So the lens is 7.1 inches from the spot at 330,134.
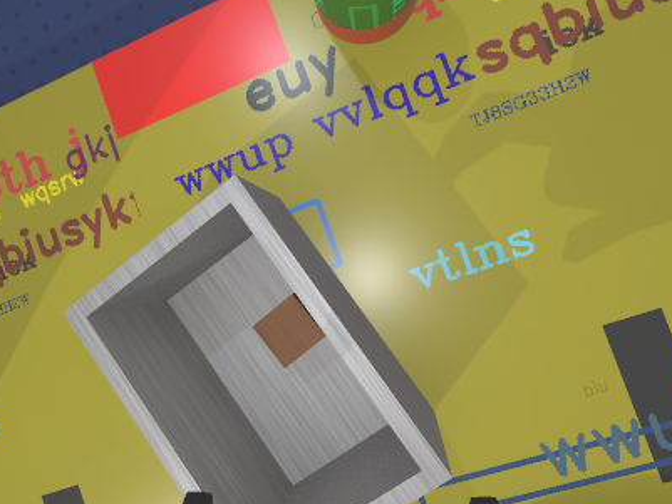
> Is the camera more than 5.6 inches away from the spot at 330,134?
yep
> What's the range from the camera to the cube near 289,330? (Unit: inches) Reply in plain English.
6.3 inches.
